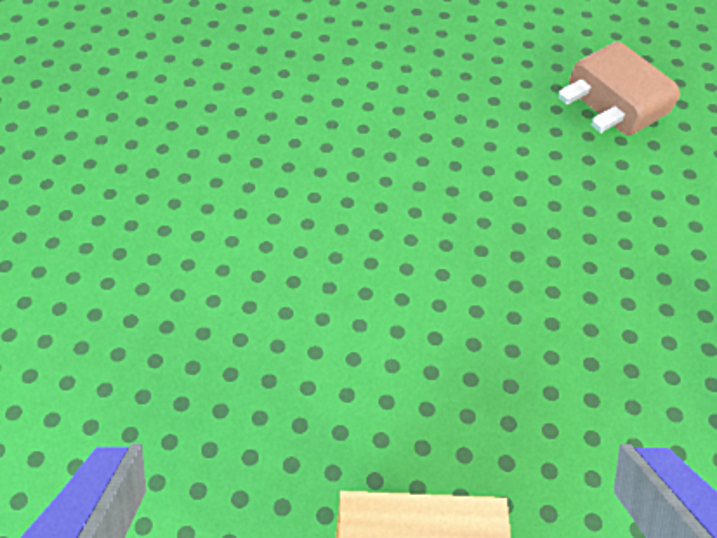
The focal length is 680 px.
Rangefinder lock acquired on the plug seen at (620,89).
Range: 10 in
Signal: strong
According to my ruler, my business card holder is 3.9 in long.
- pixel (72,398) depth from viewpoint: 8 in
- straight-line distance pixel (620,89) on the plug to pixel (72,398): 8 in
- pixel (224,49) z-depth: 11 in
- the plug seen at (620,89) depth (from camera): 10 in
